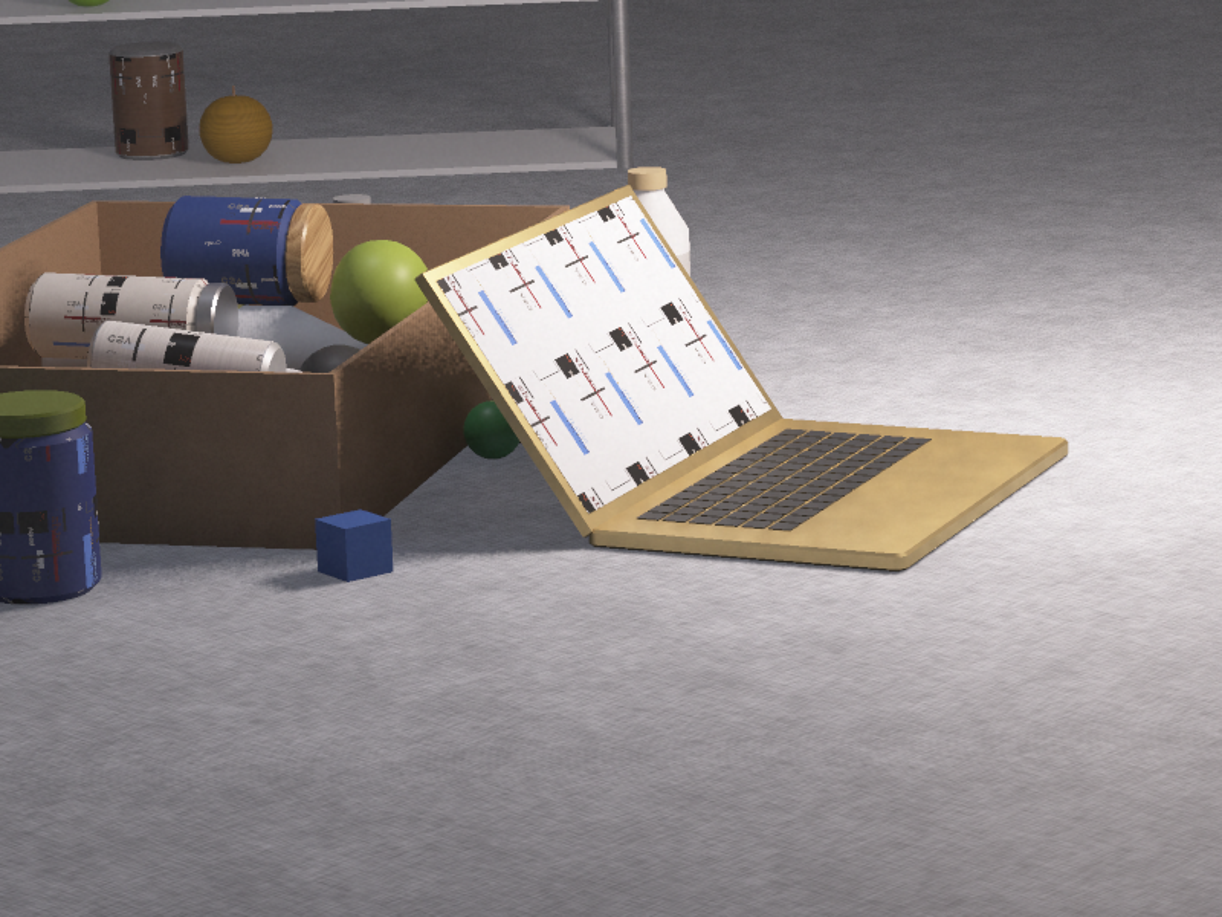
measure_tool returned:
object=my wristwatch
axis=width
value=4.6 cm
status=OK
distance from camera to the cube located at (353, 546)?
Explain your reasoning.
Physical size ≈ 4.9 cm
Endpoints: (316, 548), (391, 542)
Apparent size = √((391 − 316)² + (548 − 542)²) = 75 px
Focal length ≈ 4400 px
Depth = focal length × physical size / apparent size = 4400 × 4.9 / 75 = 287.5 cm
